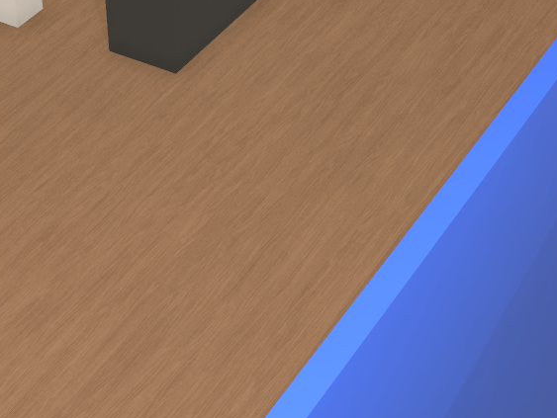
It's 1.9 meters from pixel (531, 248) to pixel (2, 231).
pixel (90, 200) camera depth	3.235 meters
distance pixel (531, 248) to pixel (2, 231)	1.9 meters
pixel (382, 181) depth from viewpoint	3.305 meters
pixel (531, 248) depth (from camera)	1.468 meters
